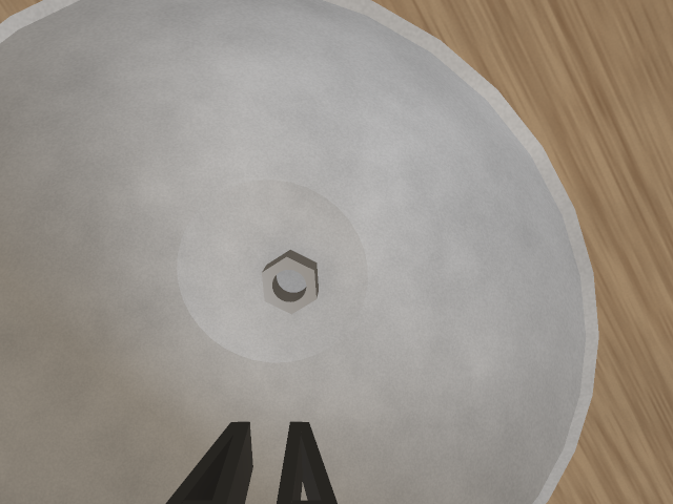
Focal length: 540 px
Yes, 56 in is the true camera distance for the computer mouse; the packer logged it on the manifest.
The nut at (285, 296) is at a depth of 7.9 in.
